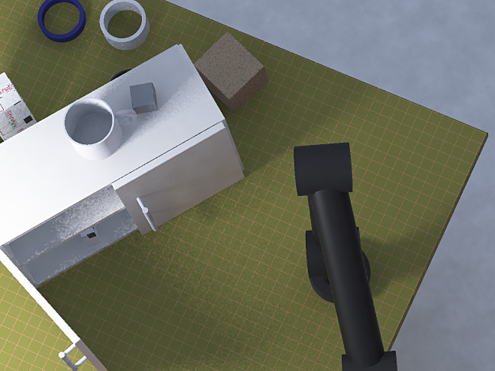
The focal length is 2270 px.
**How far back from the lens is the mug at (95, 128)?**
4.08 m

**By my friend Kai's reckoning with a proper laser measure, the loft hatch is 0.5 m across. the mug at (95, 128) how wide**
0.11 m

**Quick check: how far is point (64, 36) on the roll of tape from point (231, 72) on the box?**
0.36 m

